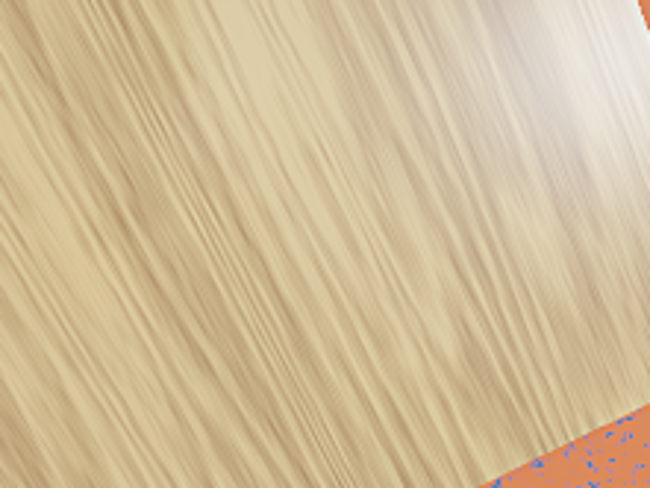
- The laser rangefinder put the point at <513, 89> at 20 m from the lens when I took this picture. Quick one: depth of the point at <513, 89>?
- It looks closer to 19.5 centimetres, so I'd double-check that 20 m.
